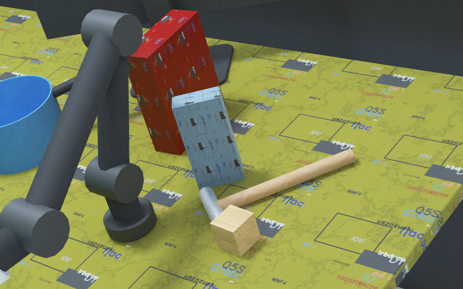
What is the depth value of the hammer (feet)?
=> 5.6 feet
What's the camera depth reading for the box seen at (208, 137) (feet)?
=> 5.7 feet
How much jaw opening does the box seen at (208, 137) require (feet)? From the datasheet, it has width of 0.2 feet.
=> 0.2 feet
